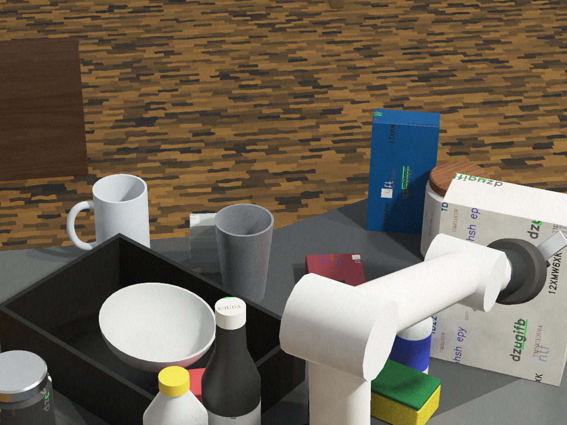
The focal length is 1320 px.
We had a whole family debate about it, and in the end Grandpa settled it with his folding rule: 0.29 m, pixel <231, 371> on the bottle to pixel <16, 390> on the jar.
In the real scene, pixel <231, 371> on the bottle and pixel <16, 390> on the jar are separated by 0.29 m, point to point.
